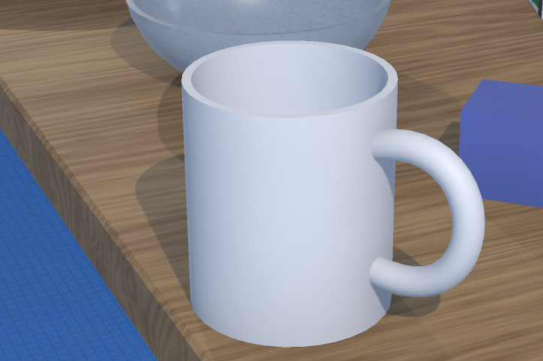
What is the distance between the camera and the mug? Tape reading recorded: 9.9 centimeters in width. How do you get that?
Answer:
Physical size = 9.9 cm, as given
Endpoints: (187, 198), (477, 185)
Size in pixels = √((477 − 187)² + (198 − 185)²) = 290 px
Focal length ≈ 1450 px
Distance = focal length × physical size ÷ size in pixels = 1450 × 9.9 ÷ 290 = 49.5 cm
